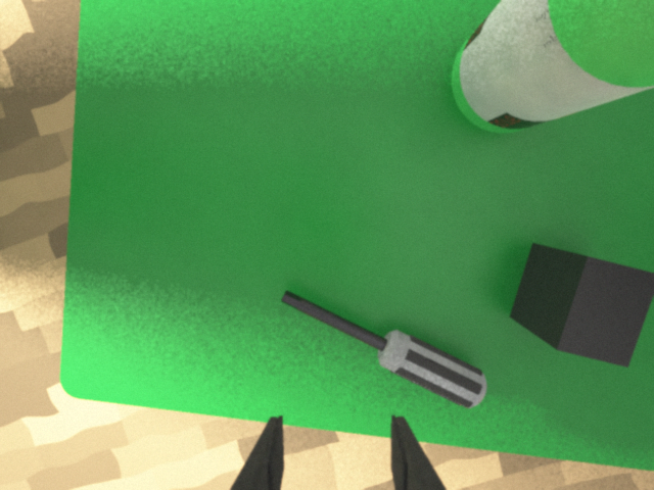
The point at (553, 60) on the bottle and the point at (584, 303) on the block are 4.3 in apart.
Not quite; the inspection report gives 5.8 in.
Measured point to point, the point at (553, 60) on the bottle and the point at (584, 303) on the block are 5.8 in apart.
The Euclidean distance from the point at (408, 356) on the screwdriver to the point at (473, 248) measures 3.8 in.
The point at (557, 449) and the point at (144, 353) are 13.3 in apart.
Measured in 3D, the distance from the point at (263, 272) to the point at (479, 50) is 8.2 in.
